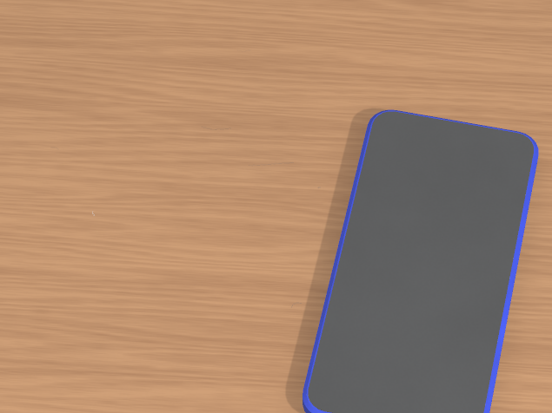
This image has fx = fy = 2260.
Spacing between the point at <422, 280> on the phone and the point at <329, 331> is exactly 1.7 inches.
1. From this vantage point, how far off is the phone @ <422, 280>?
The range from the camera to the phone @ <422, 280> is 34.4 inches.
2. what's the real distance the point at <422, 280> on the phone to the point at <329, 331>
Measured point to point, the point at <422, 280> on the phone and the point at <329, 331> are 1.7 inches apart.
